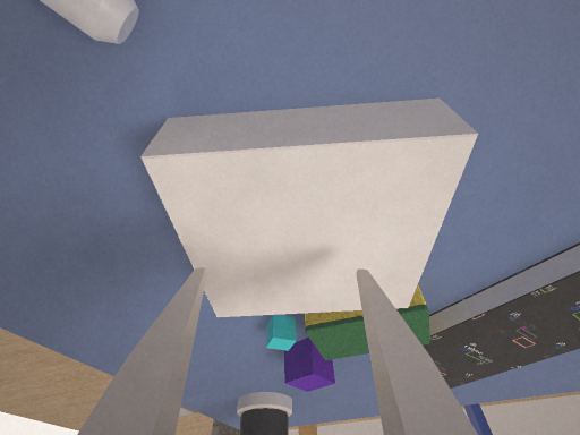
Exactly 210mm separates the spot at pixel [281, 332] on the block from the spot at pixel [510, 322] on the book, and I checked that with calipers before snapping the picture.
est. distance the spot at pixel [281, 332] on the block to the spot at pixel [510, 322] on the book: 210mm
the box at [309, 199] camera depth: 135mm
